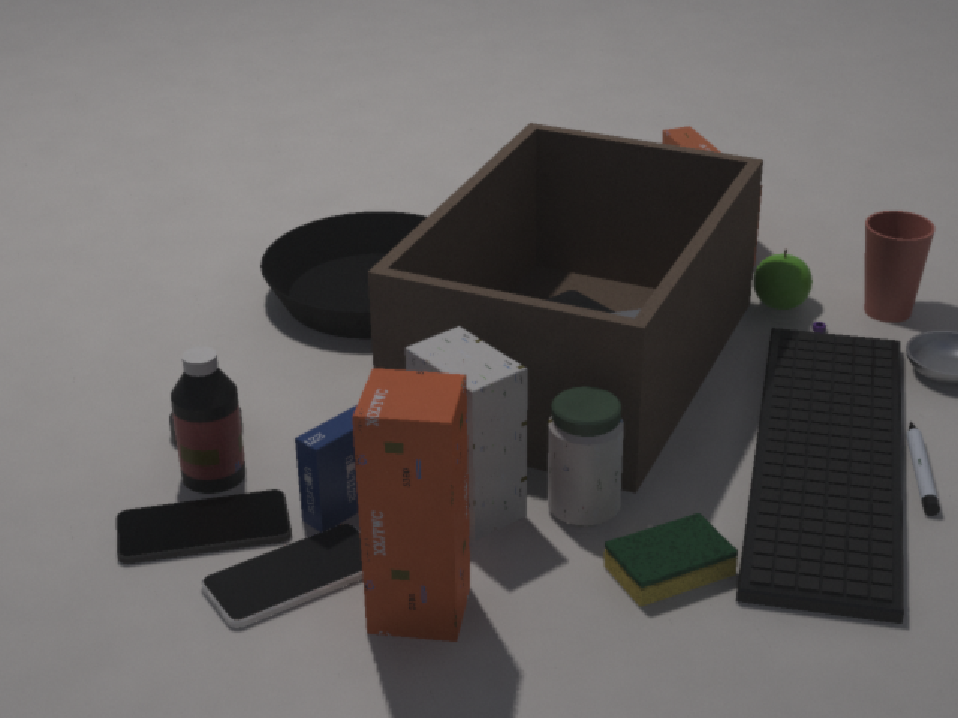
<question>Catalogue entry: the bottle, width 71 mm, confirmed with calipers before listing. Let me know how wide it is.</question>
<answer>71 mm.</answer>
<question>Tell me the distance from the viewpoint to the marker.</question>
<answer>Roughly 1678 mm.</answer>
